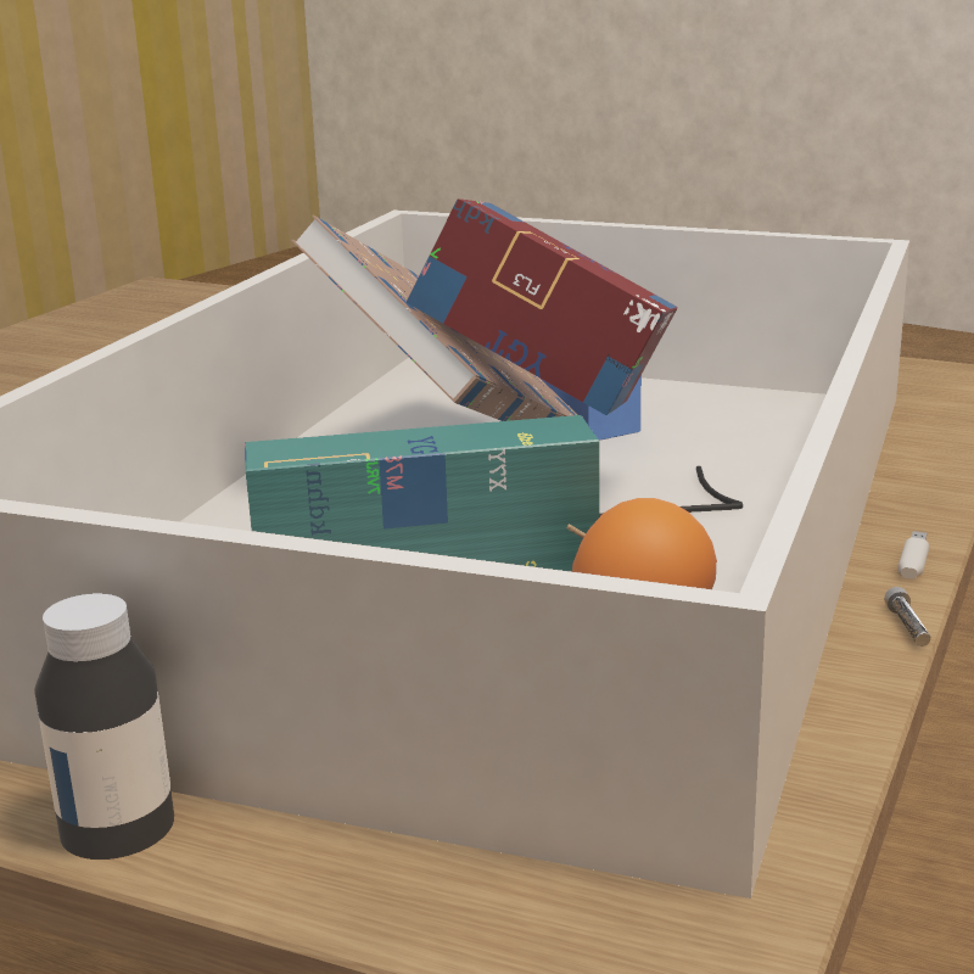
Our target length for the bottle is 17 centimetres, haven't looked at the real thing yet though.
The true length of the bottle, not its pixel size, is 10 centimetres.
